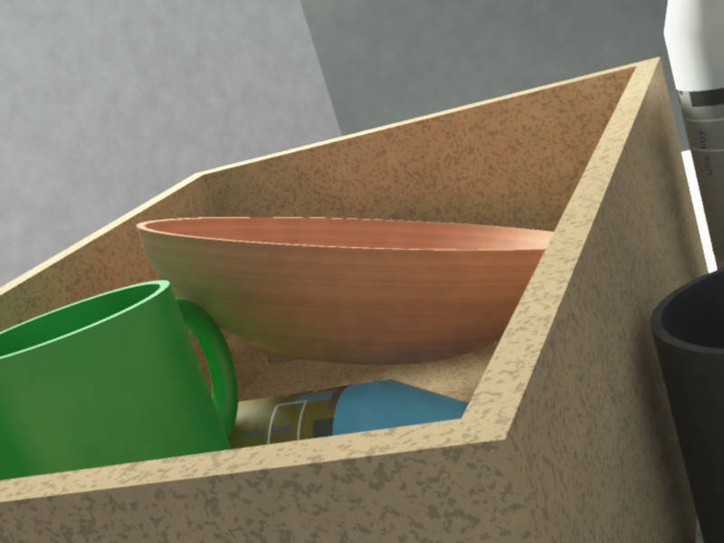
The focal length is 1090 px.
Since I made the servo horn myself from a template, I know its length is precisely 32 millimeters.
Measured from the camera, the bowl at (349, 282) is 369 millimeters away.
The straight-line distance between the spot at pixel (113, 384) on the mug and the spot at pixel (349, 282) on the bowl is 89 millimeters.
